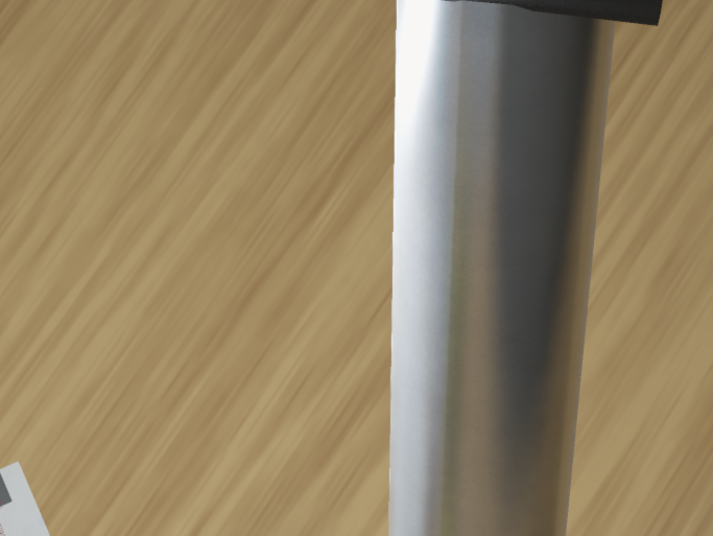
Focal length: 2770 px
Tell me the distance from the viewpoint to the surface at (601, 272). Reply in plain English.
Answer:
The camera depth at the surface at (601, 272) is 1076 millimetres.
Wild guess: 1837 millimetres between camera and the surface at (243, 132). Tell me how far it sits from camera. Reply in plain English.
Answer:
Seen from the camera, the surface at (243, 132) lies at a depth of 1109 millimetres.
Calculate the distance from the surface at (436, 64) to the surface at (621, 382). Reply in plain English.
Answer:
A string stretched from the surface at (436, 64) to the surface at (621, 382) would measure 465 millimetres.
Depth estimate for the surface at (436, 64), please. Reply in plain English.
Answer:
The surface at (436, 64) sits 609 millimetres from the camera.
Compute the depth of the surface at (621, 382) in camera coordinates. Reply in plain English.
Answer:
The surface at (621, 382) is at a depth of 1058 millimetres.
